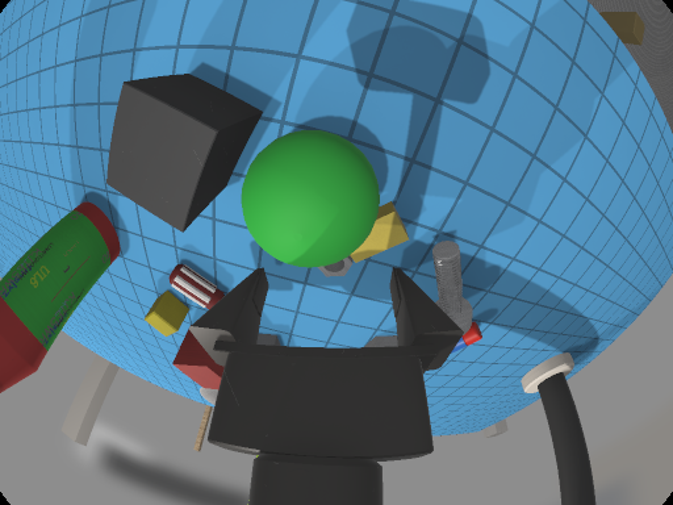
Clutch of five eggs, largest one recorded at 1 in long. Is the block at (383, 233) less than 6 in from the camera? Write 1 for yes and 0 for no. 1
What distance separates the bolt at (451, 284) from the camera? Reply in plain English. Around 5 in.
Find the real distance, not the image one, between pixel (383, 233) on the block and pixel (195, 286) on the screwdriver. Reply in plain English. I get 5 in.
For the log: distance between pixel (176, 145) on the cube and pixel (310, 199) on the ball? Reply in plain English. About 2 in.
